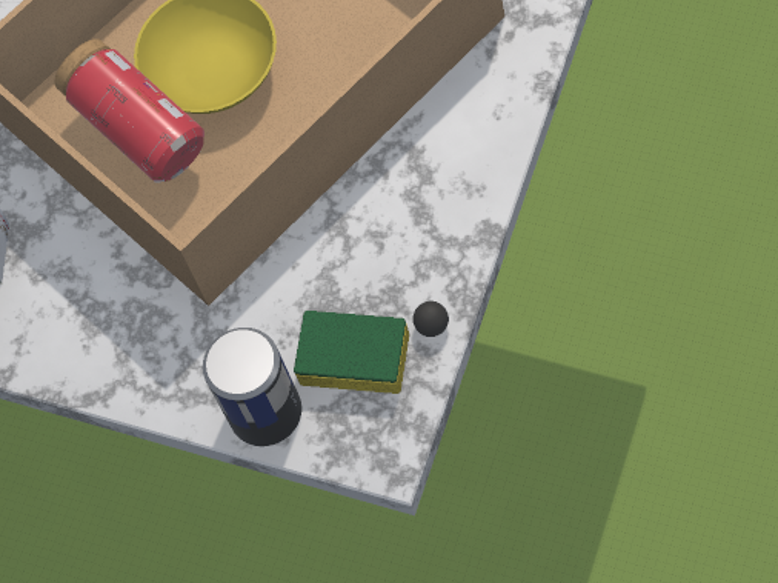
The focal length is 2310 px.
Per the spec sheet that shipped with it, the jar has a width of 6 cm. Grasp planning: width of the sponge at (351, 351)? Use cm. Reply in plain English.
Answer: 6 cm wide.
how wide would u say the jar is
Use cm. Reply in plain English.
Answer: It's 6 cm, as stated.
